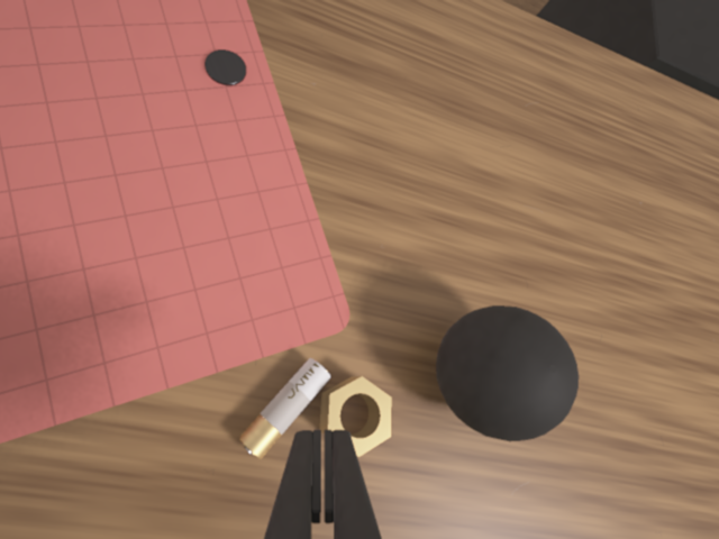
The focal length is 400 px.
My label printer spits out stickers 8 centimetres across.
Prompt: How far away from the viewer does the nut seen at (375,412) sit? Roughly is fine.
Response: It's about 21 centimetres away.

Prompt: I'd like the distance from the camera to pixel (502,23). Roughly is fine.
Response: I'd estimate 33 centimetres.

